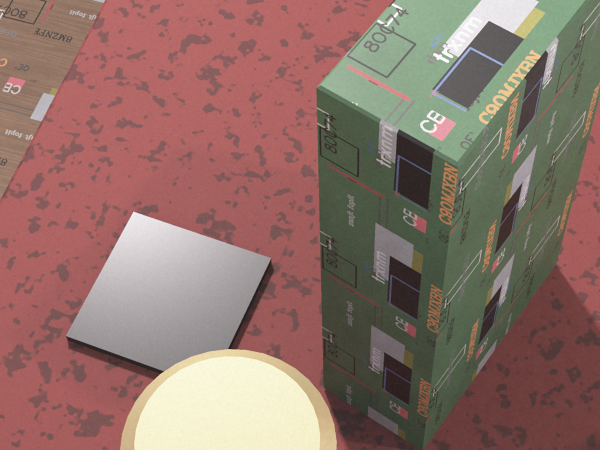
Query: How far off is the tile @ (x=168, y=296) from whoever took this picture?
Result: Approx. 51.2 cm
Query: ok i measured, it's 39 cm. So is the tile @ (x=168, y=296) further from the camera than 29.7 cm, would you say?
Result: Yes
